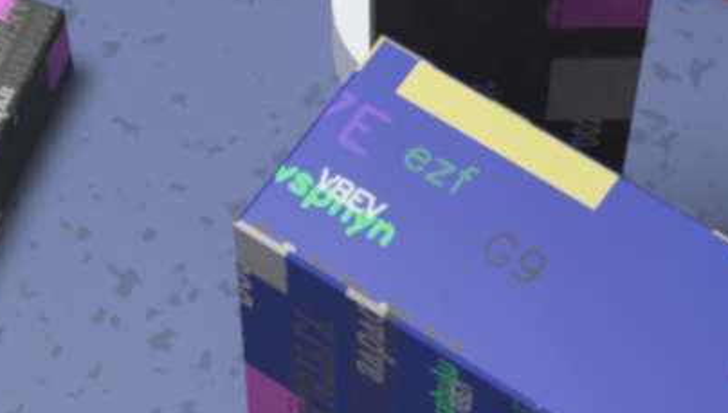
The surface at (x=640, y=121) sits 25 inches from the camera.
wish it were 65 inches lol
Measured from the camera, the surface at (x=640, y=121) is 25 inches away.
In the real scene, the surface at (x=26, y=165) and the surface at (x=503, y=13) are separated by 7 inches, point to point.
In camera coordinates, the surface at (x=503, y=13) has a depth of 18 inches.
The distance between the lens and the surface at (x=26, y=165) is 24 inches.
